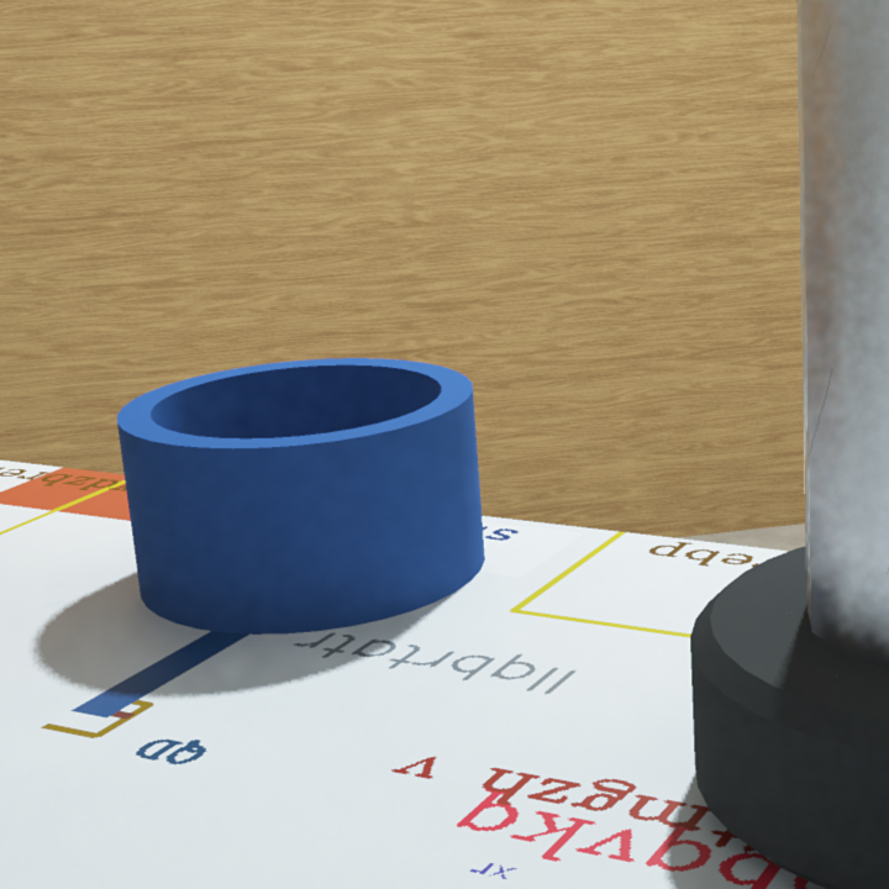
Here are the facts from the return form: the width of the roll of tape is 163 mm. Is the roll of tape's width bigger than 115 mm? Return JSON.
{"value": true}

